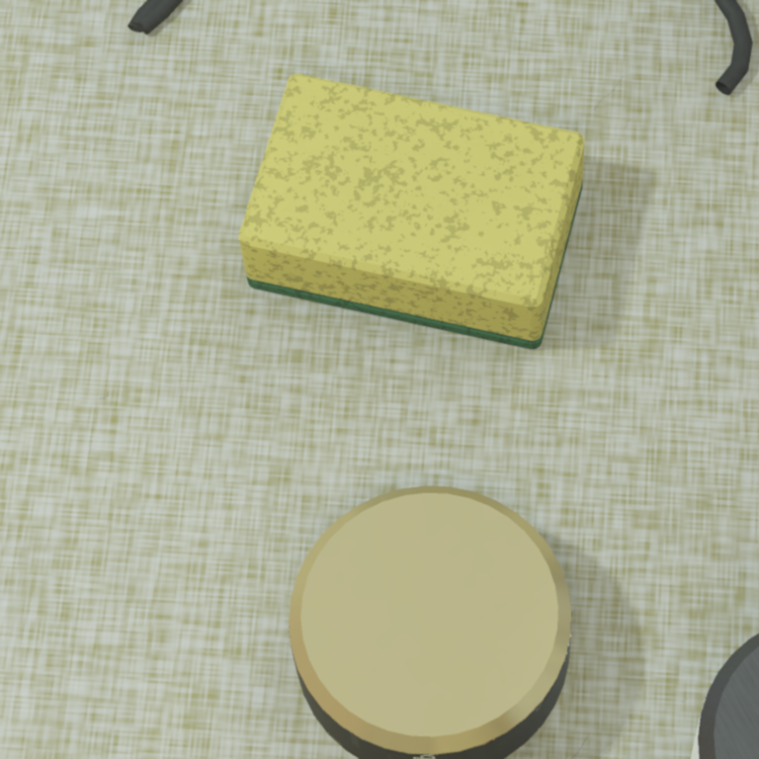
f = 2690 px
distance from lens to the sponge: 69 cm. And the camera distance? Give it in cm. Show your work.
Depth ≈ 69.0 cm (given)
So the depth is 69.0 cm.
